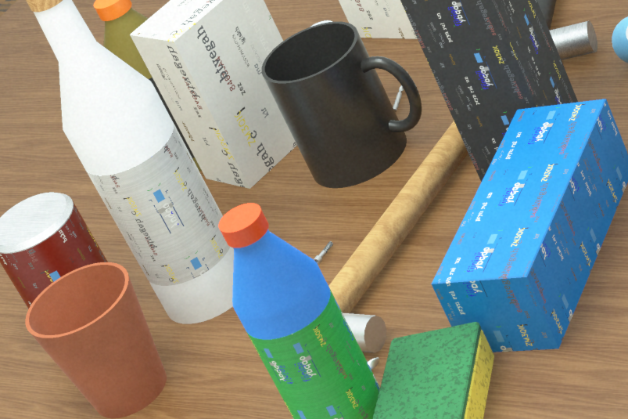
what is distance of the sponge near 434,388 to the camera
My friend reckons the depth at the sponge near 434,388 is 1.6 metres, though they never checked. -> ~1.38 metres
